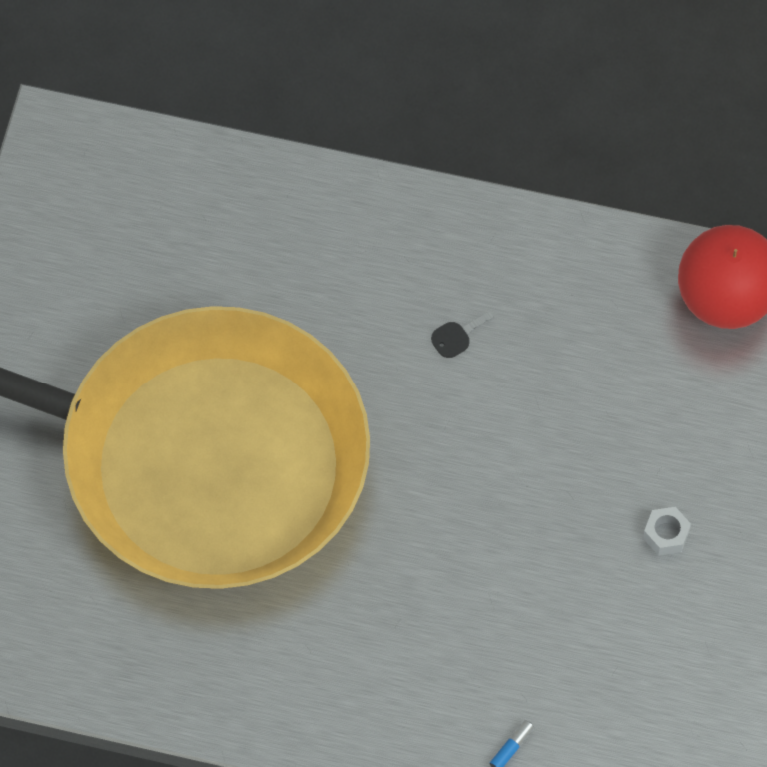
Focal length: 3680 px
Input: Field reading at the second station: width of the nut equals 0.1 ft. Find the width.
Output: 0.1 ft.
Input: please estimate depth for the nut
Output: 9.1 ft.
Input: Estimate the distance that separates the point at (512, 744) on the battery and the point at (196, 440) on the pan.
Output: 1.1 ft.
